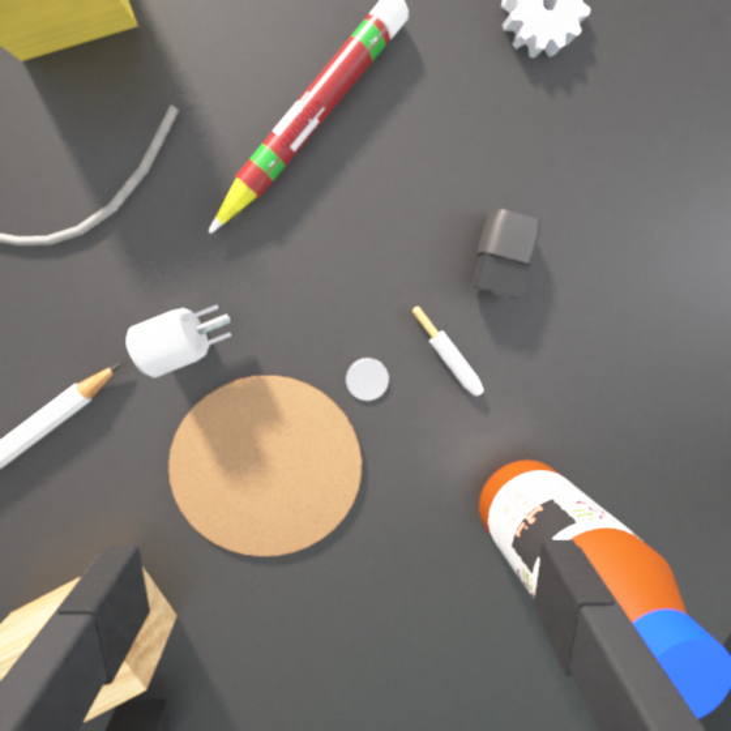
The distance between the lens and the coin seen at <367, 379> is 0.235 m.
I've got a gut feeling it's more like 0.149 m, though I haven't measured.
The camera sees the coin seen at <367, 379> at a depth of 0.235 m.
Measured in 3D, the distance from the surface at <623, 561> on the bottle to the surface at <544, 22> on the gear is 0.226 m.
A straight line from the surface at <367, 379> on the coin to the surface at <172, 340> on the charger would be 0.093 m long.
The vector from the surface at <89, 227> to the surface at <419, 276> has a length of 0.153 m.
